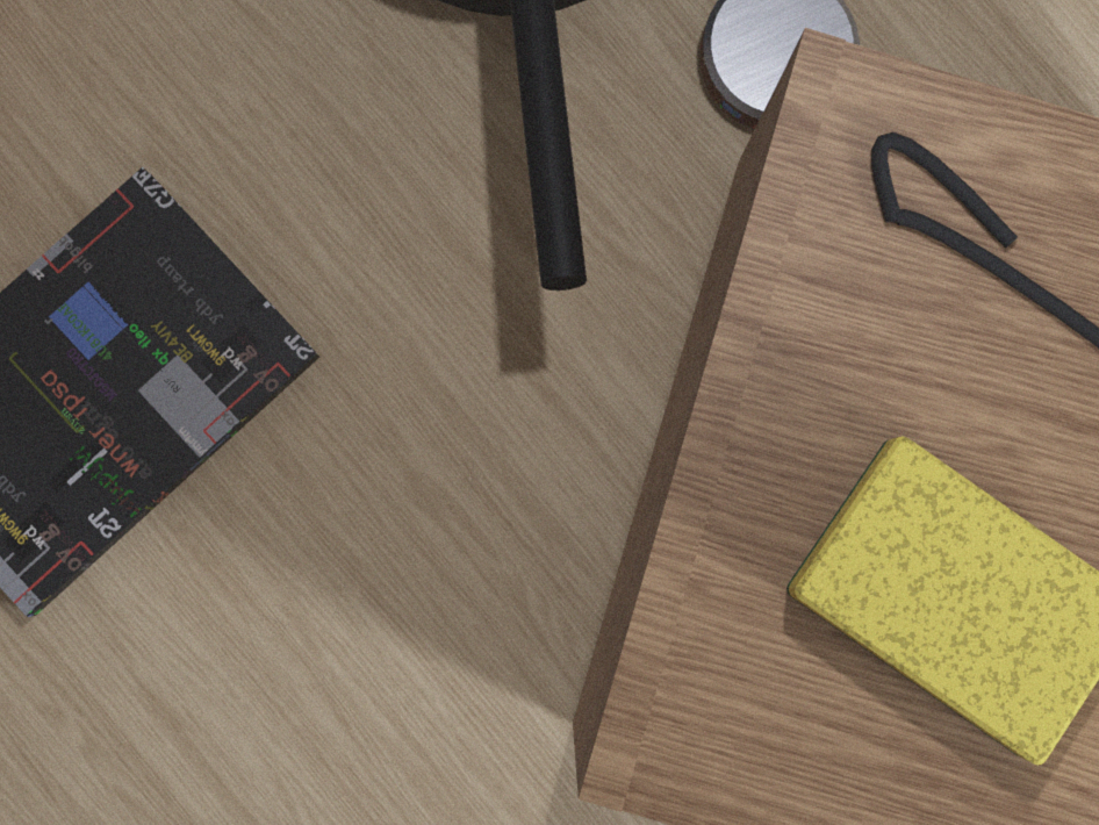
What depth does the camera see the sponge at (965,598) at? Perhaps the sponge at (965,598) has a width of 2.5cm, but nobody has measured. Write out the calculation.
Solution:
Physical size ~ 7.4 cm
Edge pixels: (910, 679), (1022, 518)
Size in the image = sqrt((1022 - 910)**2 + (679 - 518)**2) = 196 px
Focal length ~ 1910 px
Depth = focal length * physical size / size in the image = 1910 * 7.4 / 196 = 72.1 cm
